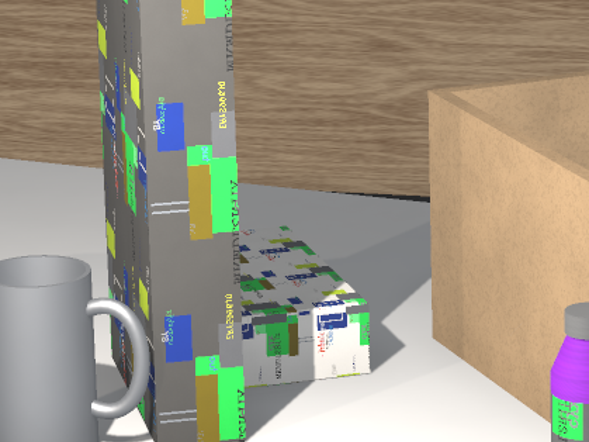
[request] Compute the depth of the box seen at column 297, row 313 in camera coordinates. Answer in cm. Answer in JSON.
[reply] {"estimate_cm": 229}
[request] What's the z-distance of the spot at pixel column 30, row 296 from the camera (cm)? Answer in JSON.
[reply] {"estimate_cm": 214}
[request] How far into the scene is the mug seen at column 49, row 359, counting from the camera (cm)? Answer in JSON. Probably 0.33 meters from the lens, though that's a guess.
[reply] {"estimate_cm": 215}
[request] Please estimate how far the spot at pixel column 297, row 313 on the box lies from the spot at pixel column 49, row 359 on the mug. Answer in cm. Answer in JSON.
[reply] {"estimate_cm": 21}
